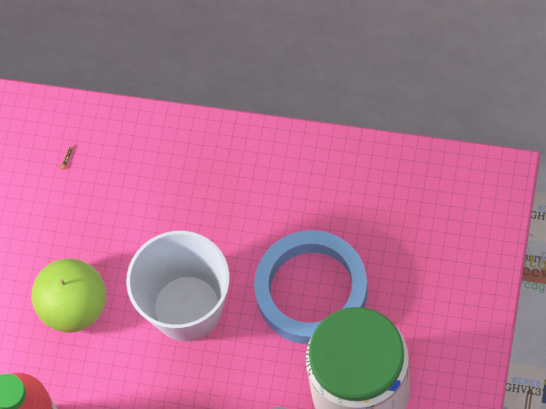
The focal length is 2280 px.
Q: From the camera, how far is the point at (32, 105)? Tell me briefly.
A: Around 2.18 m.
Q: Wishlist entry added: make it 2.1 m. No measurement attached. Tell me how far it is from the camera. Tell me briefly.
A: Close to 2.18 m.
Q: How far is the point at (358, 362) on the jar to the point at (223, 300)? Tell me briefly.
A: Looks like 0.15 m.
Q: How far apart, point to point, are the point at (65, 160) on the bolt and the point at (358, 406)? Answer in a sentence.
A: I'd say 0.4 m.
